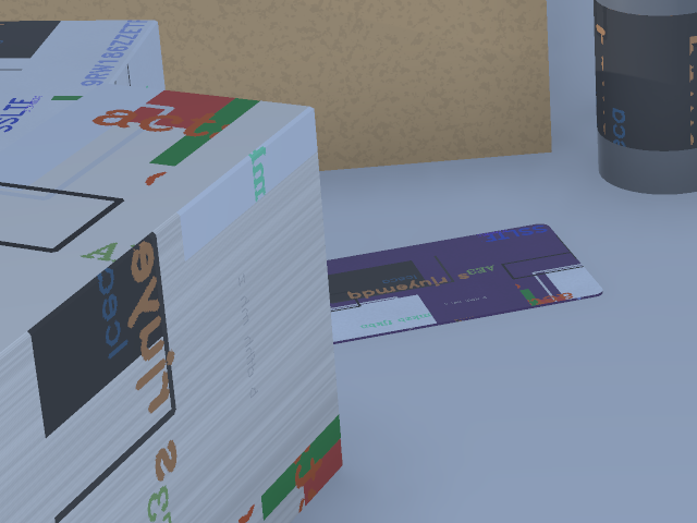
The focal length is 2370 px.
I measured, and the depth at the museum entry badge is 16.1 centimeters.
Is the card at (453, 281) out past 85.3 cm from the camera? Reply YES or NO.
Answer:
NO.
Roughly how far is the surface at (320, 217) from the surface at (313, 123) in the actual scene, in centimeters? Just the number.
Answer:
2.5
